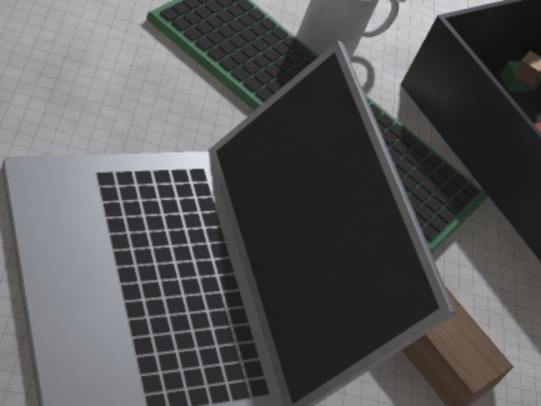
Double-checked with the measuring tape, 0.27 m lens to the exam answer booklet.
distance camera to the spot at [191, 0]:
1.189 m
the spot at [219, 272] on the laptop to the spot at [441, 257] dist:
0.262 m
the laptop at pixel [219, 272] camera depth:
0.965 m
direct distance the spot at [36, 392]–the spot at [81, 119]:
0.318 m
